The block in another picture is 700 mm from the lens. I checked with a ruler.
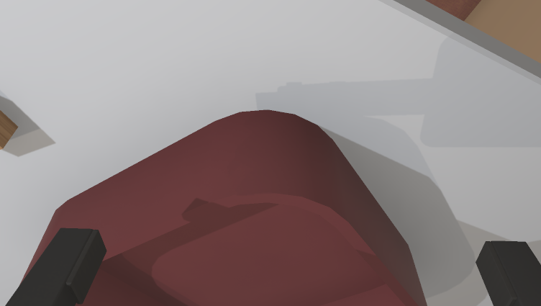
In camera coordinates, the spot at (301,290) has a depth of 284 mm.
